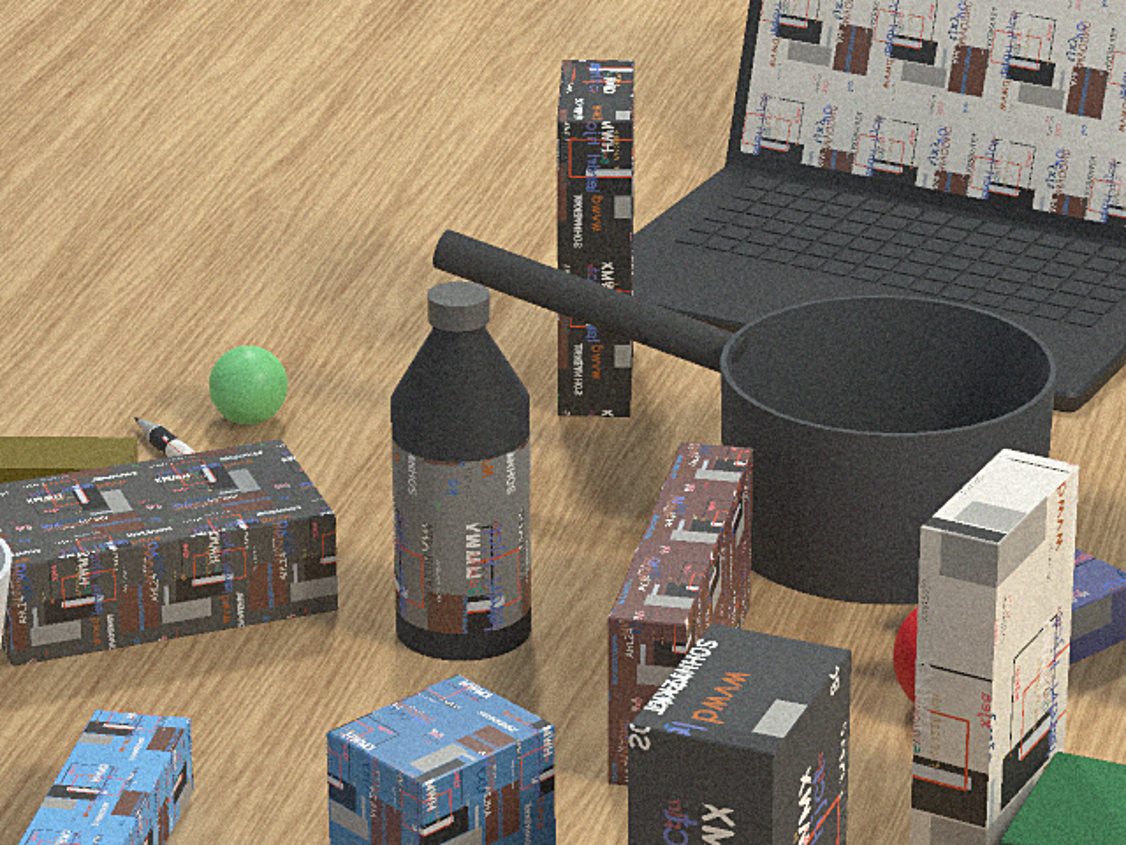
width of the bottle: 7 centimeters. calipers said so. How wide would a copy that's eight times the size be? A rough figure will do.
56 centimeters
